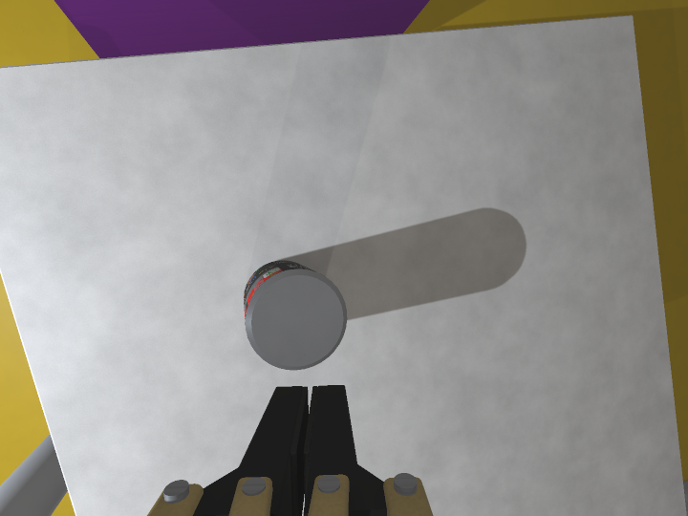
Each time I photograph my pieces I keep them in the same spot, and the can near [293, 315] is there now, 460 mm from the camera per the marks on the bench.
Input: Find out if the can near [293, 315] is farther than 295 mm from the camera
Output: yes
